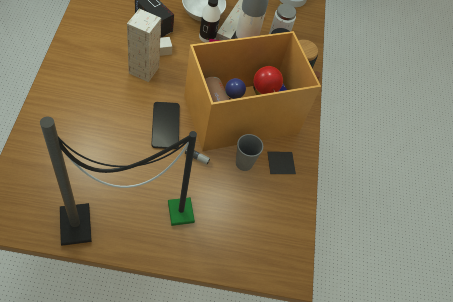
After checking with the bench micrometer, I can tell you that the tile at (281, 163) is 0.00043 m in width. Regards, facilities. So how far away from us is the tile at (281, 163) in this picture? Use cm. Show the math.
0.00043 m can't be right, so I'll go by the picture.
True size ≈ 7.2 cm
Opposite edges: (269, 162), (293, 162)
Size in the image = 293 - 269 = 24 px
Focal length ≈ 500 px
Depth = focal length · true size / size in the image = 500 · 7.2 / 24 = 150.0 cm
